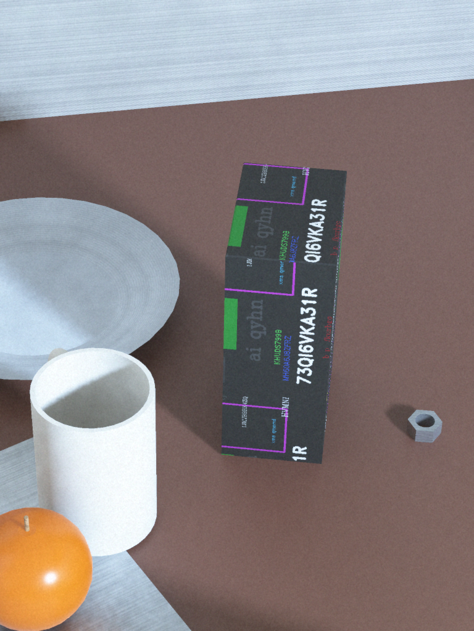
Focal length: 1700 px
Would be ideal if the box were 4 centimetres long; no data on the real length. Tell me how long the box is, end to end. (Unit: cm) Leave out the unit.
18.4
